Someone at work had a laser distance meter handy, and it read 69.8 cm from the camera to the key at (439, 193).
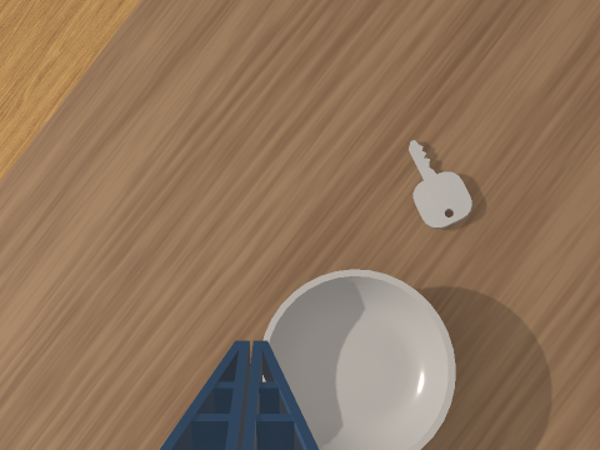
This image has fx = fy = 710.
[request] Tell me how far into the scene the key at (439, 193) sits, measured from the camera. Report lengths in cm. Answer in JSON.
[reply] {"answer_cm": 69.8}
